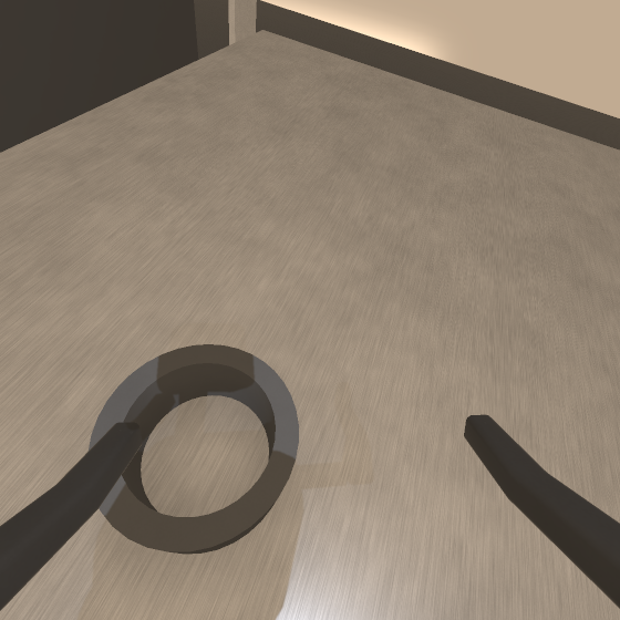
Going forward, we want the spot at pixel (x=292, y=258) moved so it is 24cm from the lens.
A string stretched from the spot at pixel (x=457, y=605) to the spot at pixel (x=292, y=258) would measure 27.1cm.
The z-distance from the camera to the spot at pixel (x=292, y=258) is 32.3cm.
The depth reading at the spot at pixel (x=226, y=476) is 20.3cm.
